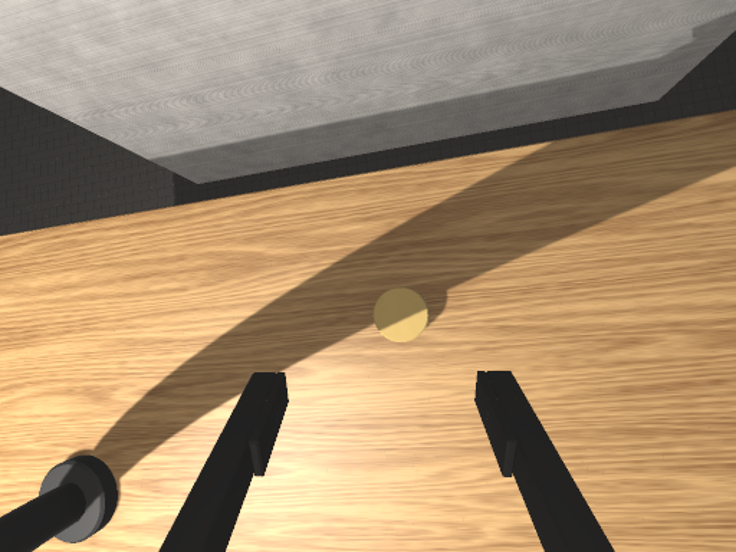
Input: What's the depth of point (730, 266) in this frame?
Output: 0.331 metres
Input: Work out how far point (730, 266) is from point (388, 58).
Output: 0.667 metres
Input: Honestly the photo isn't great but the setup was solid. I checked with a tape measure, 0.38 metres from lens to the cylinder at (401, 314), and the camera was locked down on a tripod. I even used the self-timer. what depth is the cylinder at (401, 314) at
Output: 0.38 metres
